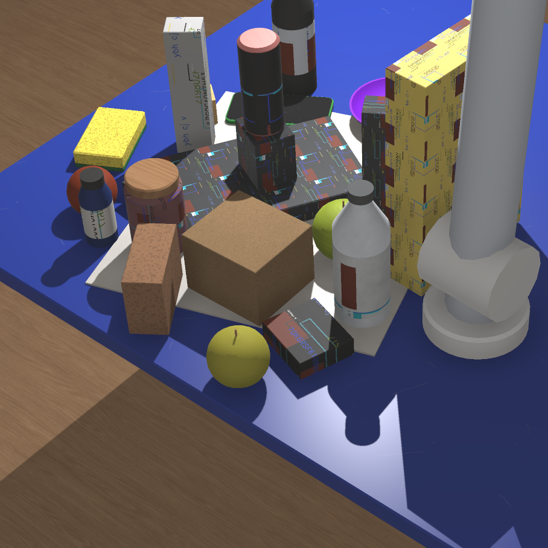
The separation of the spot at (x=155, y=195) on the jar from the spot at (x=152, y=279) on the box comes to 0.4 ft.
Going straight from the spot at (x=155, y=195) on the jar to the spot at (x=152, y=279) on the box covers 0.4 ft.
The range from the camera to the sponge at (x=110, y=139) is 6.3 ft.
